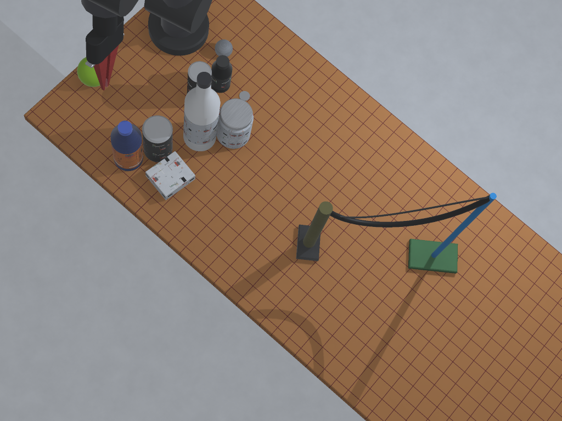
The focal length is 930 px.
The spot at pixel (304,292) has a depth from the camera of 2.08 m.
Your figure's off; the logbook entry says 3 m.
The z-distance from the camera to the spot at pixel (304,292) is 3 m.
